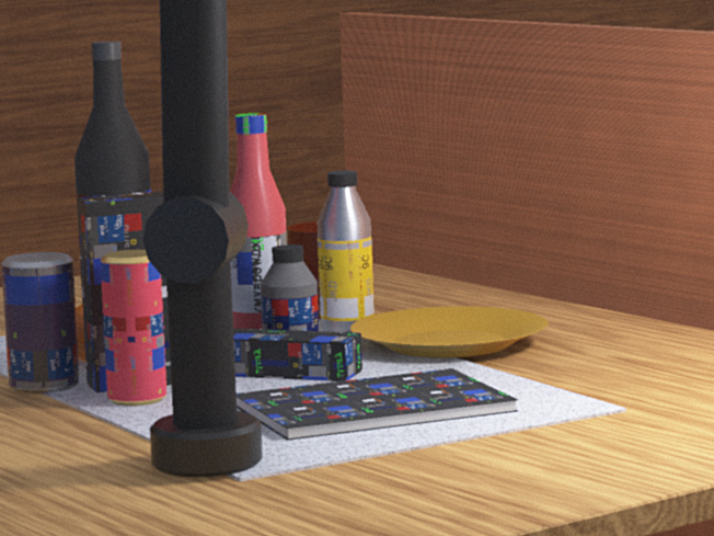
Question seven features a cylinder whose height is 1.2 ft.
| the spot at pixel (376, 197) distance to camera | 9.8 ft |
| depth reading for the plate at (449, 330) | 7.8 ft |
